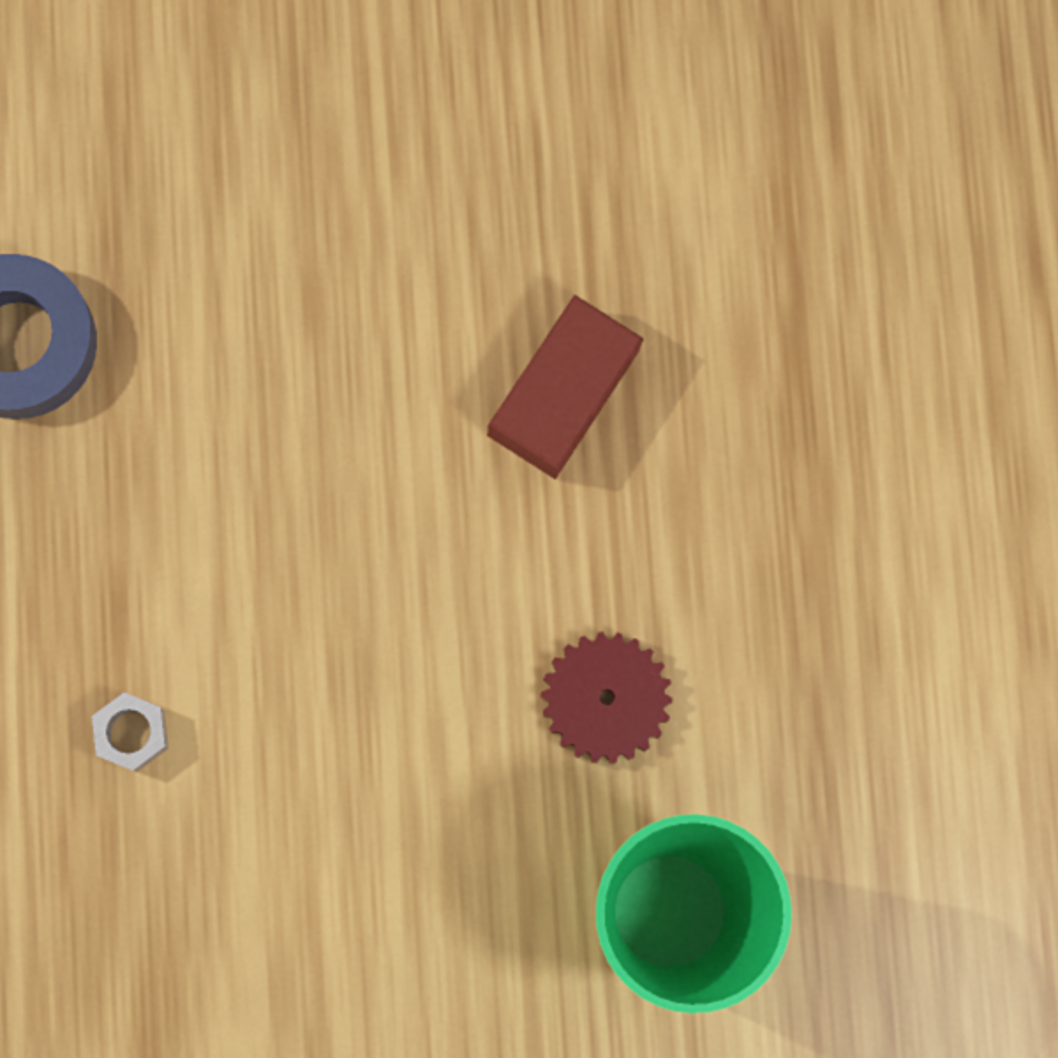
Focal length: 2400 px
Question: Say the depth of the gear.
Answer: Its depth is about 921mm.

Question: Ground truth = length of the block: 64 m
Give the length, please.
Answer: It looks closer to 64mm, so I'd double-check that 64 m.

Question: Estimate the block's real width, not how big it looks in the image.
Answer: About 33mm across.

